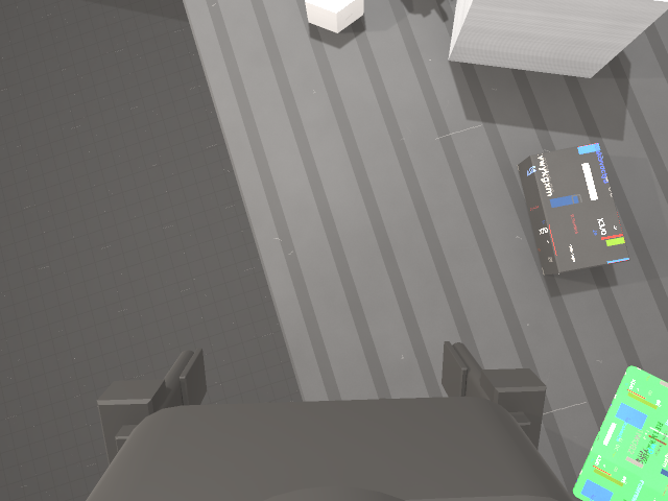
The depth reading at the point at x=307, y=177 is 265 millimetres.
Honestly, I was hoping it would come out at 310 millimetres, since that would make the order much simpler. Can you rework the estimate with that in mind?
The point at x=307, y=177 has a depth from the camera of 265 millimetres.
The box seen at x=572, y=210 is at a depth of 234 millimetres.
